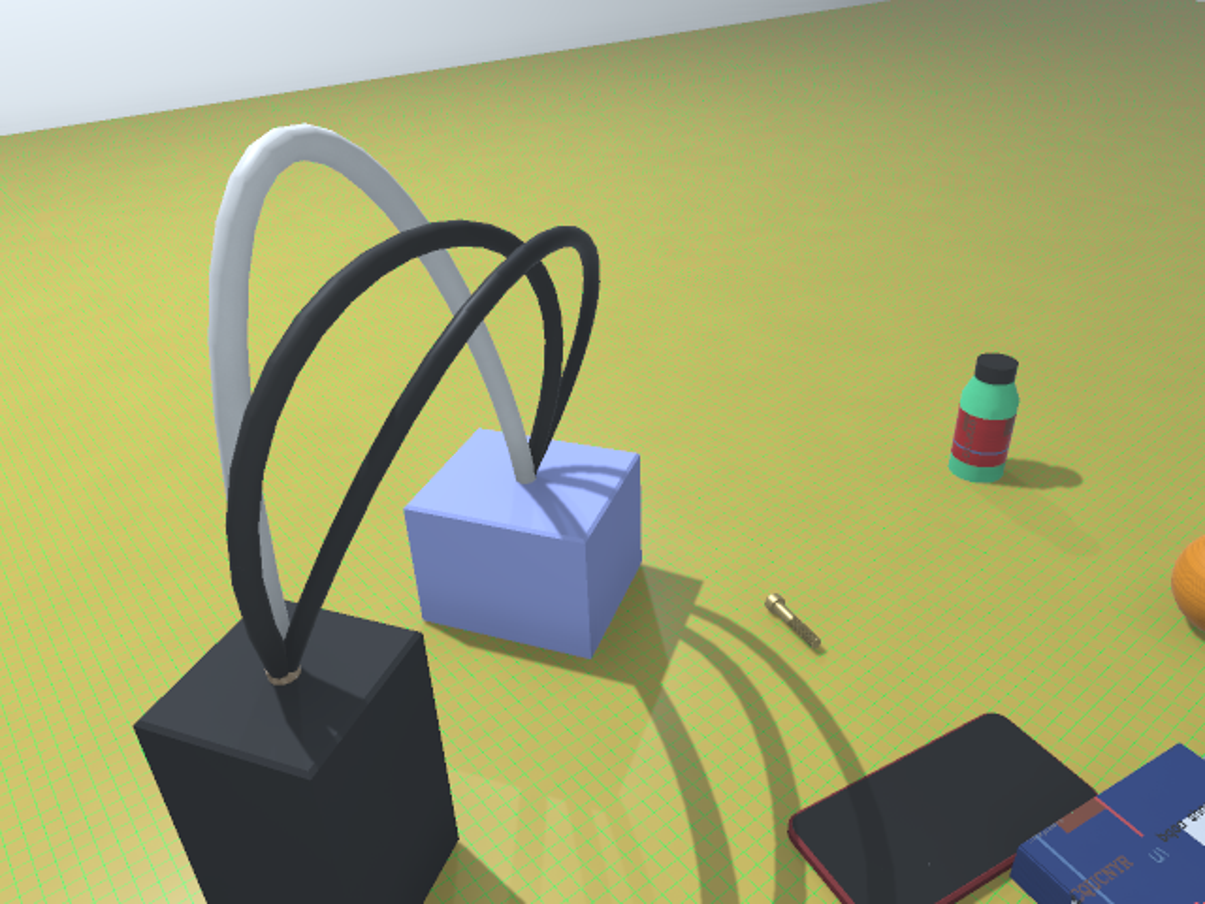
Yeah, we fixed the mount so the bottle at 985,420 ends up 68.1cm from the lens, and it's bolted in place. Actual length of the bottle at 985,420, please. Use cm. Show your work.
Depth ≈ 68.1 cm (from the question)
Endpoints: (973, 480), (998, 354)
Size in the image = sqrt((998 - 973)^2 + (480 - 354)^2) = 128 px
Focal length ≈ 930 px
Real size = depth * size in the image / focal length = 68.1 * 128 / 930 = 9.4 cm
